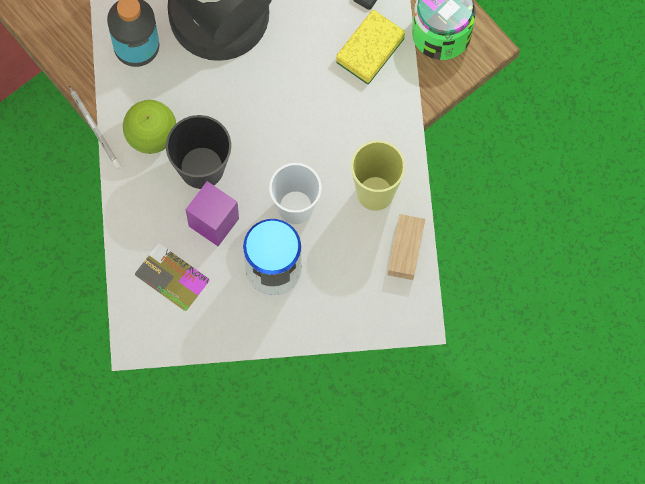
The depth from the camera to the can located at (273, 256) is 2.7 m.
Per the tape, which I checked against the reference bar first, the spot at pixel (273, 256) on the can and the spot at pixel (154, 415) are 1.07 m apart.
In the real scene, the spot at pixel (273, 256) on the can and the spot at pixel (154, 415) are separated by 1.07 m, point to point.
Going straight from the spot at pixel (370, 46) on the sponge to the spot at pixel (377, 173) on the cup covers 0.18 m.
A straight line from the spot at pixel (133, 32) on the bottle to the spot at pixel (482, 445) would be 1.22 m long.
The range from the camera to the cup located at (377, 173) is 2.82 m.
